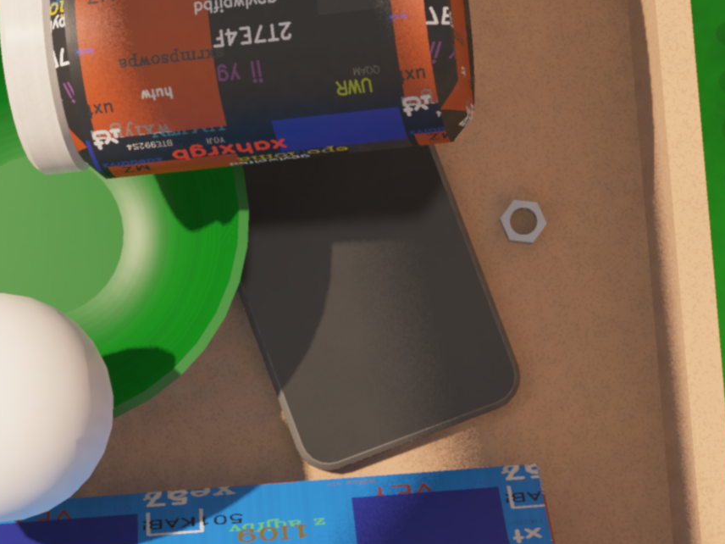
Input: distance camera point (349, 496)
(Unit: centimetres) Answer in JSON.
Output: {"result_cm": 109.3}
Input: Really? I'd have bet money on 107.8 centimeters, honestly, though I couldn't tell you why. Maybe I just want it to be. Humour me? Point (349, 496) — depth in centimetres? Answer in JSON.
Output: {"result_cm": 109.3}
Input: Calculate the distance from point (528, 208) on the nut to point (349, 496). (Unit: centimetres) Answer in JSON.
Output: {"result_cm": 11.2}
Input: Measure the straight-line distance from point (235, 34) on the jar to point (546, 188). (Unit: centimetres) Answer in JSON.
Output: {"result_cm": 16.7}
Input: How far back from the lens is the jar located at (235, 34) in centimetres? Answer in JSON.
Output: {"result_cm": 100.5}
